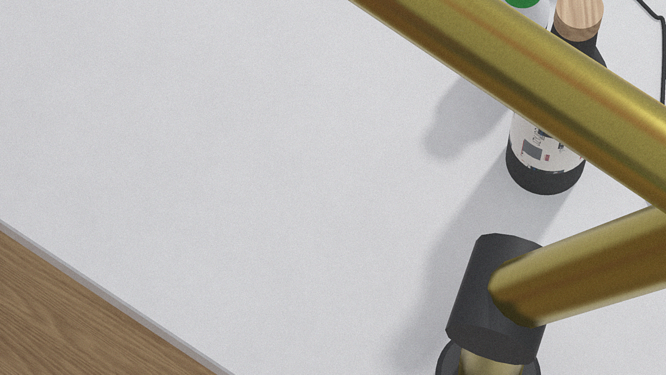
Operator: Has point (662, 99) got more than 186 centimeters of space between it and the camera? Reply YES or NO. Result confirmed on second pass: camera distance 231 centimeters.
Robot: YES
